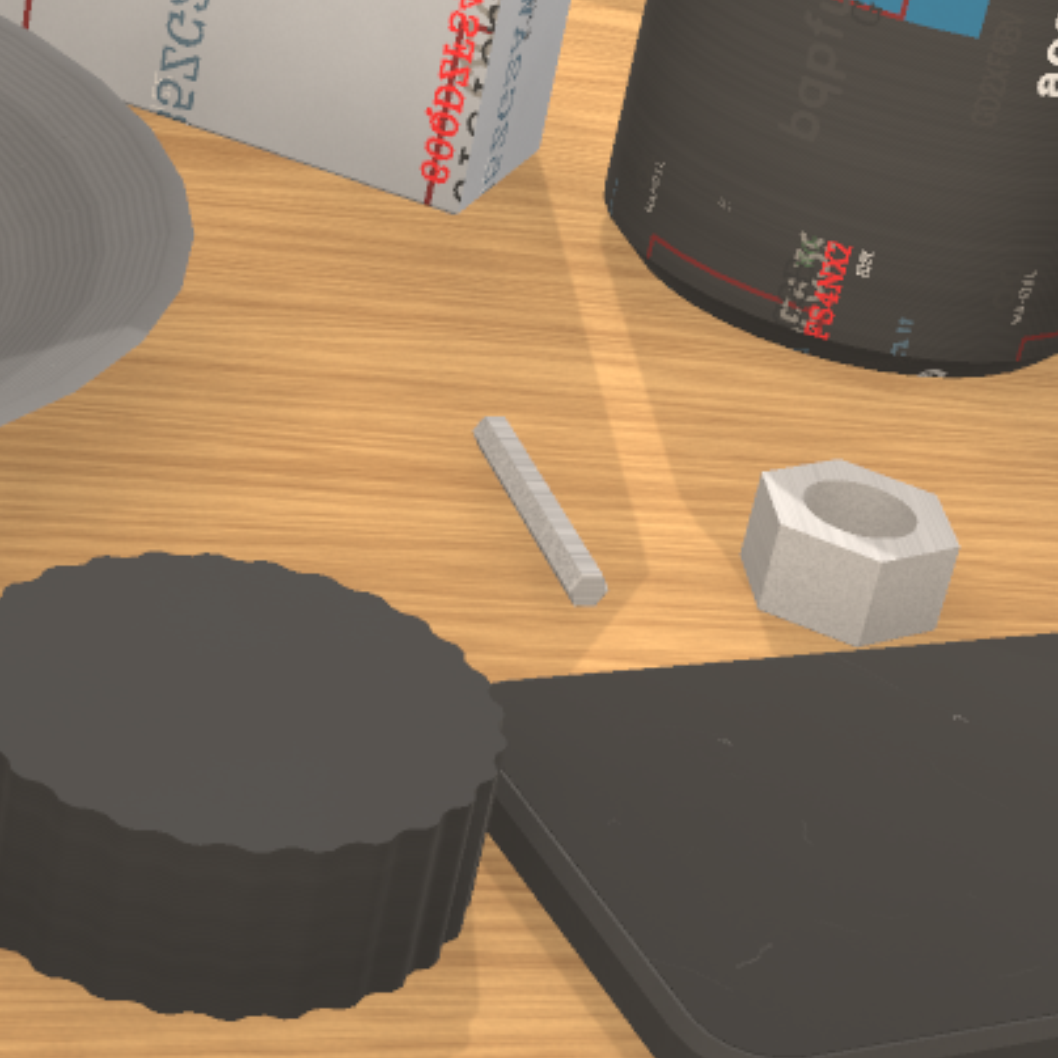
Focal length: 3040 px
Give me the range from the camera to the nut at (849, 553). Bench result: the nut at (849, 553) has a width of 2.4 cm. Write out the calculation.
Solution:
Real size = 2.4 cm (given)
Edge pixels: (751, 520), (947, 586)
Size in the image = √((947 − 751)² + (586 − 520)²) = 207 px
Depth = focal length × real size / size in the image = 3040 × 2.4 / 207 = 35.2 cm
